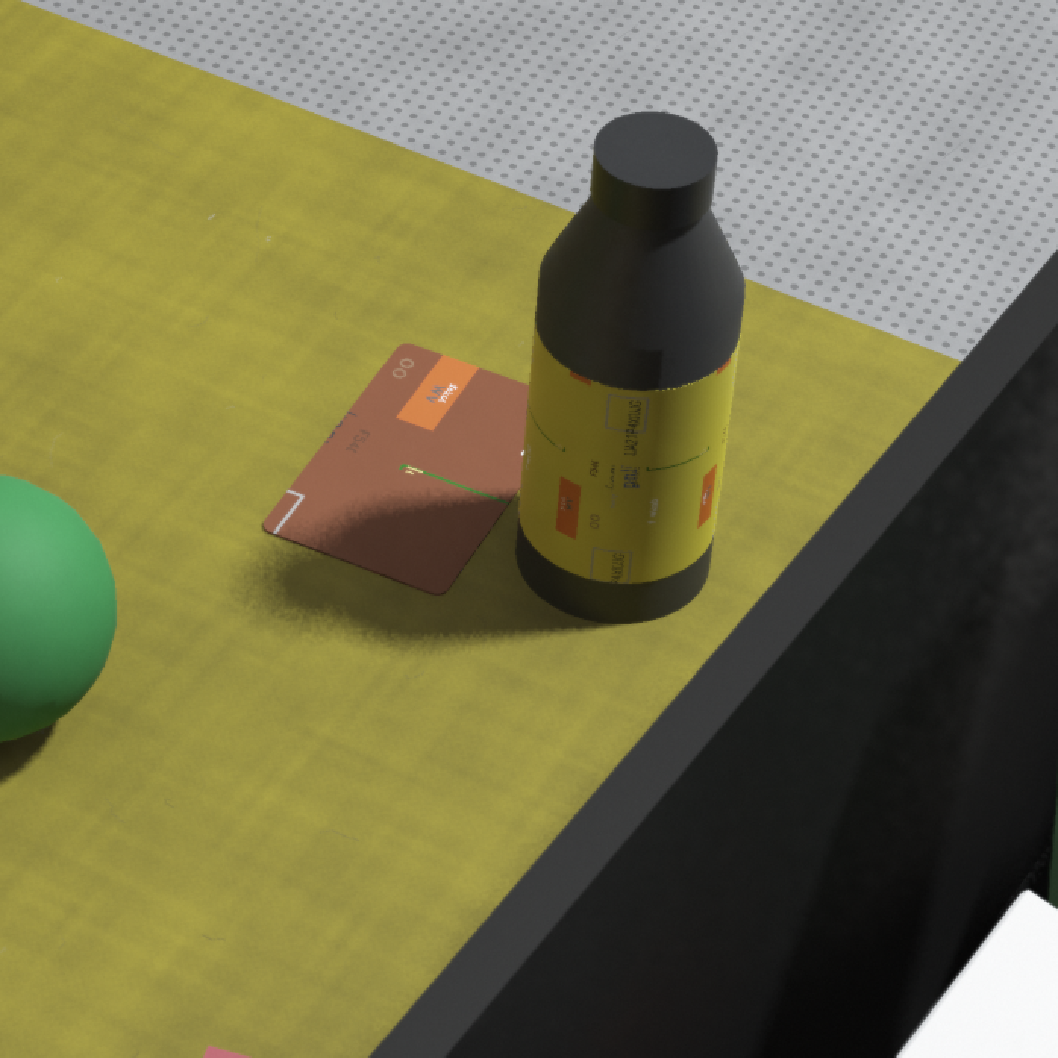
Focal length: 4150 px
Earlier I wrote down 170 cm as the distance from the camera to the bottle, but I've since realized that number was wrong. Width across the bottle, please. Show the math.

Distance ≈ 103.3 cm
Edge pixels: (532, 355), (733, 379)
Size in pixels = sqrt((733 - 532)^2 + (379 - 355)^2) = 202 px
Physical size = distance * size in pixels / focal length = 103.3 * 202 / 4150 = 5.0 cm
